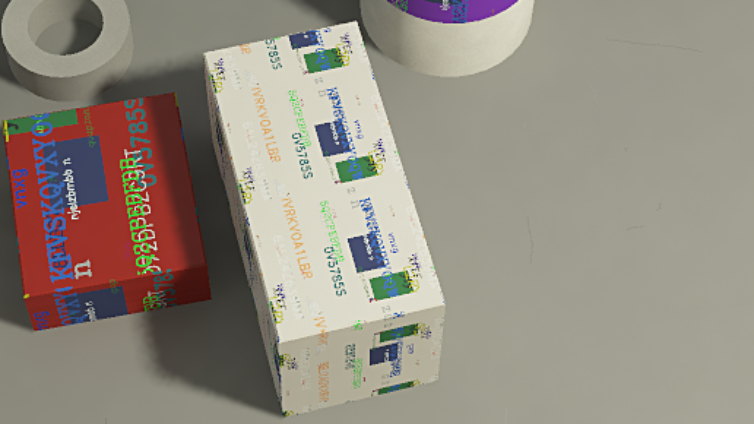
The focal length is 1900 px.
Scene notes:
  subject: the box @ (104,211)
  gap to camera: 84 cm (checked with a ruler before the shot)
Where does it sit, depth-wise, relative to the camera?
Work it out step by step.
Distance ≈ 84.0 cm (from the question)
There's nothing to calculate: the depth is 84.0 cm.
